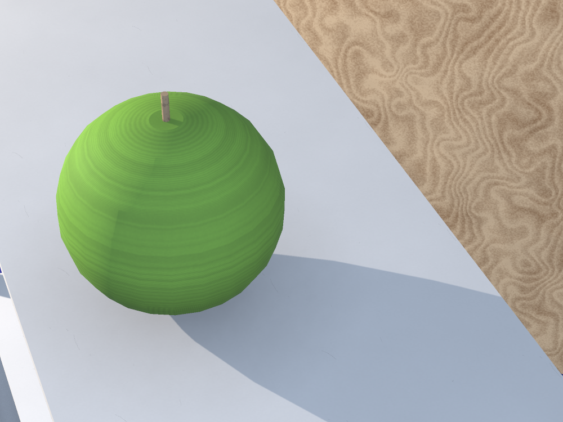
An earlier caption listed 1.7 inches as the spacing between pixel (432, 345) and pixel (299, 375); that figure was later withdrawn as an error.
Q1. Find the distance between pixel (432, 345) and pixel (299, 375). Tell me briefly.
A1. The direct distance between pixel (432, 345) and pixel (299, 375) works out to 1.9 inches.

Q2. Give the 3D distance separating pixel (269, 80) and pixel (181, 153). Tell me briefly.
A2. The 3D distance between pixel (269, 80) and pixel (181, 153) comes to 6.2 inches.

